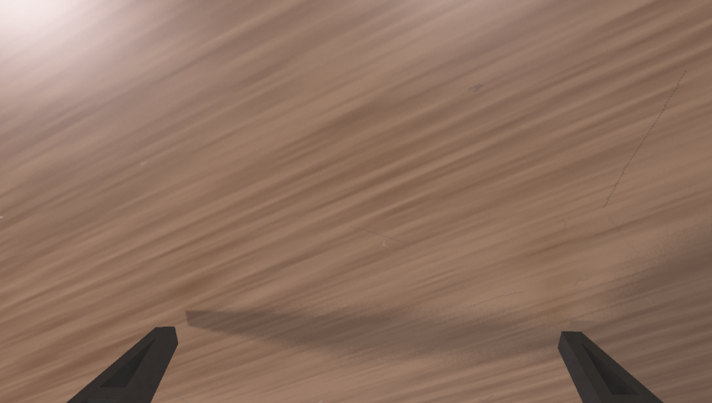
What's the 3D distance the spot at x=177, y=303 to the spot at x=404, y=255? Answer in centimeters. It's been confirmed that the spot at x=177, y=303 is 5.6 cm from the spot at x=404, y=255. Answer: 5.6 cm
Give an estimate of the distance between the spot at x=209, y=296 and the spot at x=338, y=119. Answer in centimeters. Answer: around 5.4 cm
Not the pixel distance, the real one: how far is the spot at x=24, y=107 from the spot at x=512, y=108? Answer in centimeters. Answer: around 9.5 cm
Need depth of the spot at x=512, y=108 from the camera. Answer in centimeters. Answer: around 9.2 cm
